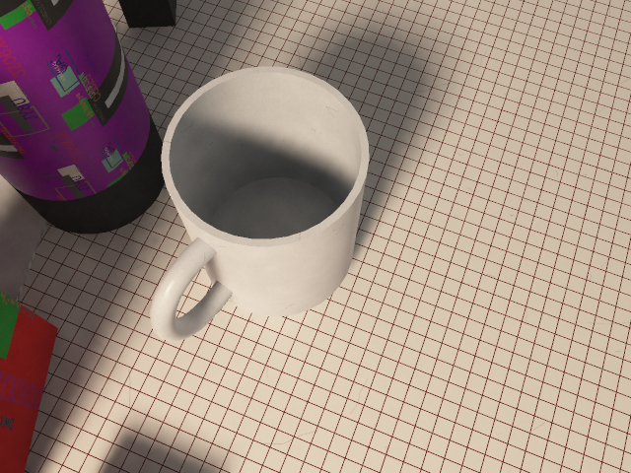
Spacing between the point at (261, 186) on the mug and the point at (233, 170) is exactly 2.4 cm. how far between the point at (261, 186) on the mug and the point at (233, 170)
2.4 cm
